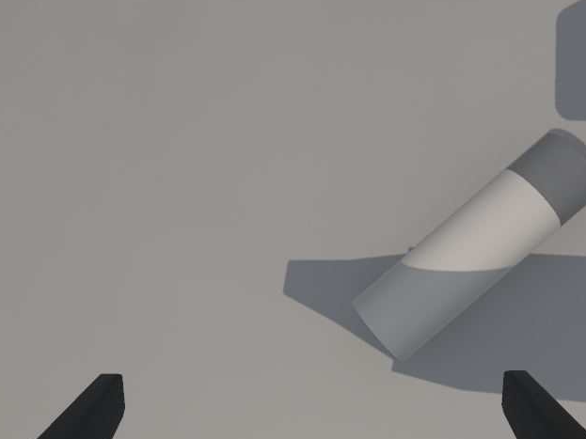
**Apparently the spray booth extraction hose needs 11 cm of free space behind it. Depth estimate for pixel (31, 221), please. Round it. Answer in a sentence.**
The depth of pixel (31, 221) is 22 cm.

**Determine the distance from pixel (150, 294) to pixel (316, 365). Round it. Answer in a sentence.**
From pixel (150, 294) to pixel (316, 365) it is 6 cm.

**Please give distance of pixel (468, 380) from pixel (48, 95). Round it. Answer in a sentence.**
Measured in 3D, the distance from pixel (468, 380) to pixel (48, 95) is 17 cm.

